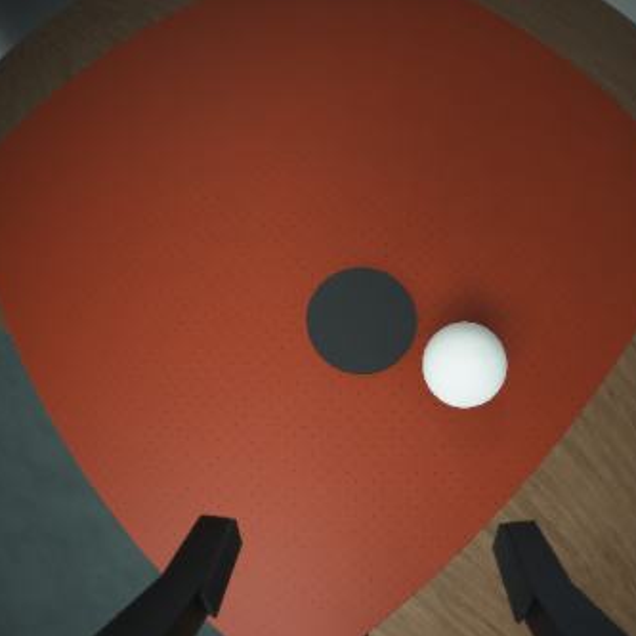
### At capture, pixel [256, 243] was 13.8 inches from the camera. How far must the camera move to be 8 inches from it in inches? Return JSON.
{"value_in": 5.8}

